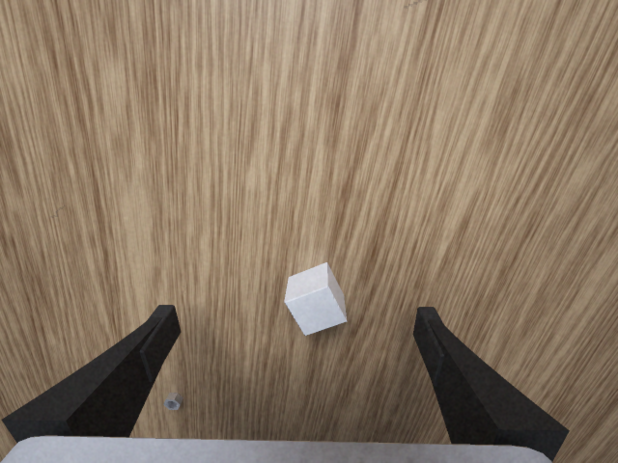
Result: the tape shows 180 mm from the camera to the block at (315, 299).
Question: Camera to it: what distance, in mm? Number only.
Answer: 180

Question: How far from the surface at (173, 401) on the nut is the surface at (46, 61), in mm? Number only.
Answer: 262

